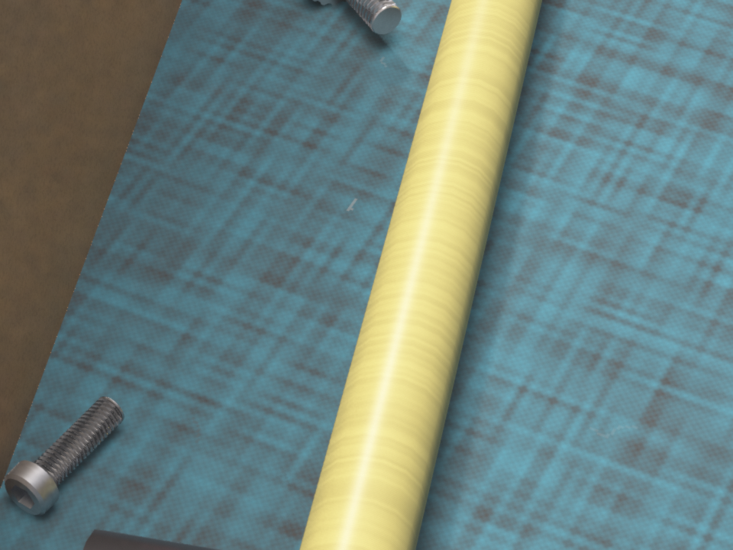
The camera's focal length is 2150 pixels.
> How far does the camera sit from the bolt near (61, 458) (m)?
0.496
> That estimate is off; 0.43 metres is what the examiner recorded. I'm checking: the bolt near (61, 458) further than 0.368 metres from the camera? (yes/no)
yes
